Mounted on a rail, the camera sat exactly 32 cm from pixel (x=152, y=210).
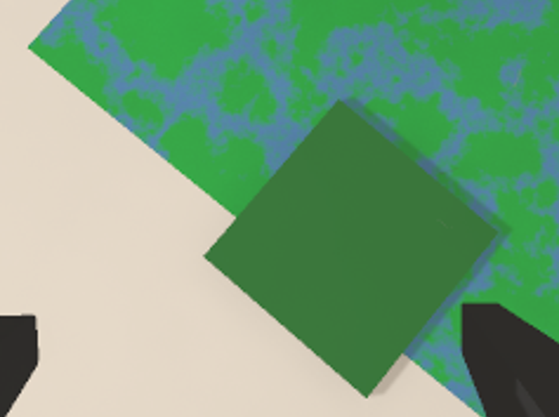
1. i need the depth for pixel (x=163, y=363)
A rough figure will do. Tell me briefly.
That's 32 cm.
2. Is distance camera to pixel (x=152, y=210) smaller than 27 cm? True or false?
false
